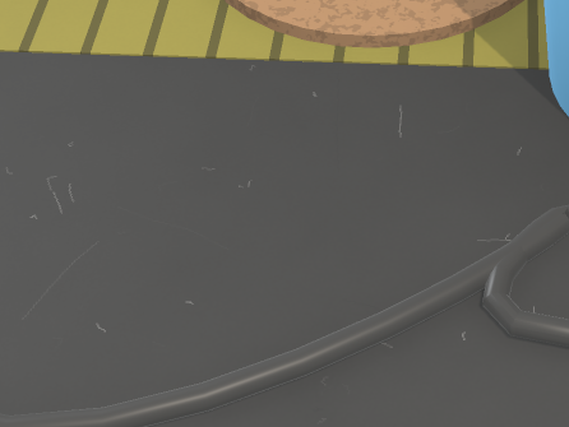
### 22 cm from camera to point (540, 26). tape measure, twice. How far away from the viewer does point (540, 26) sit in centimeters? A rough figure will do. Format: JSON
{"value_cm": 22}

